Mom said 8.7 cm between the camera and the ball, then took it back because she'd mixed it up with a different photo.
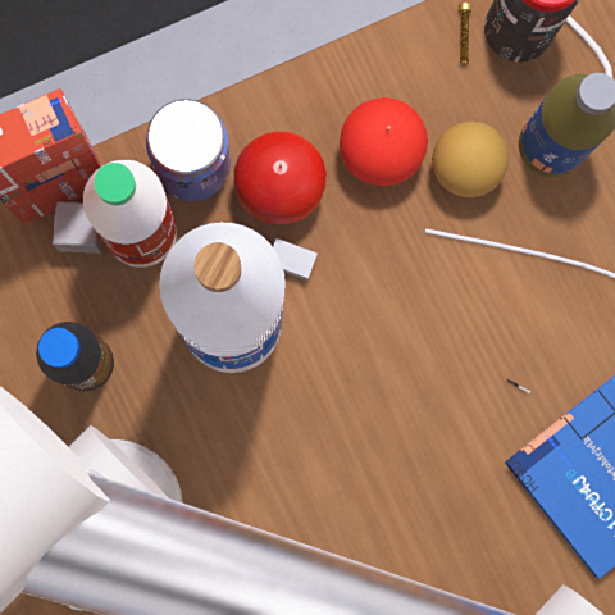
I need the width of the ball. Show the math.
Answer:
Distance ≈ 103.0 cm
Edges: (432, 159), (508, 159)
Size in pixels = 508 - 432 = 76 px
Focal length ≈ 1190 px
Real size = distance * size in pixels / focal length = 103.0 * 76 / 1190 = 6.6 cm
